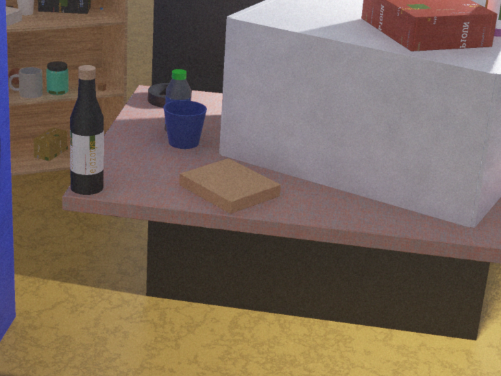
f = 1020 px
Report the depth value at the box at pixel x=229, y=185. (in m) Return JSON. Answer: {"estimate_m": 1.83}
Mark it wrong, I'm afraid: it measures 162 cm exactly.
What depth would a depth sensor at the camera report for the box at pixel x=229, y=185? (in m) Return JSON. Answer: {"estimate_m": 1.62}
